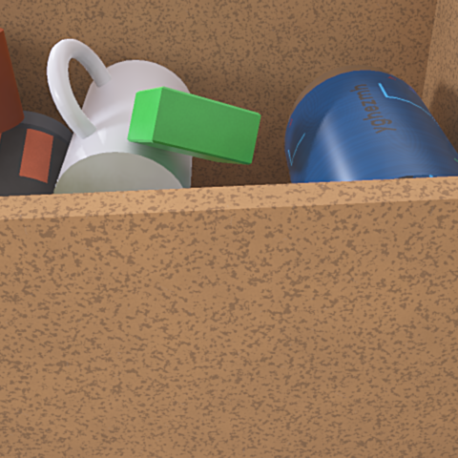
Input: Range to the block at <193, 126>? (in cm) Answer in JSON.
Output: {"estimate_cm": 29.1}
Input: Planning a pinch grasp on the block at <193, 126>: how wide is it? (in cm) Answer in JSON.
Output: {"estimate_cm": 2.7}
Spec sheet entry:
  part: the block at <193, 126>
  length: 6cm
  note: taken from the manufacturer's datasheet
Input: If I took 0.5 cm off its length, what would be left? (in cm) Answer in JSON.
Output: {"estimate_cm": 5.5}
